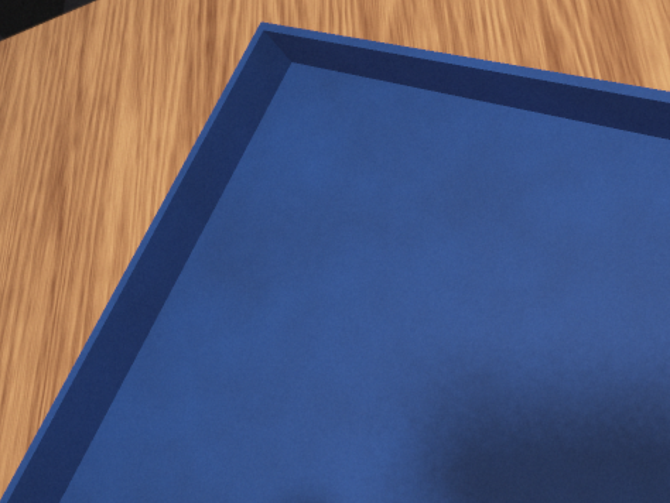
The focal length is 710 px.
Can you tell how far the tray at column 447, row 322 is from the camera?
27 centimetres
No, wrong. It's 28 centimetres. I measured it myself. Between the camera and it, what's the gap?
28 centimetres
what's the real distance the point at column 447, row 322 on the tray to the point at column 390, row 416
4.2 centimetres
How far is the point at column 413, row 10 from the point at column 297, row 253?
13.6 centimetres
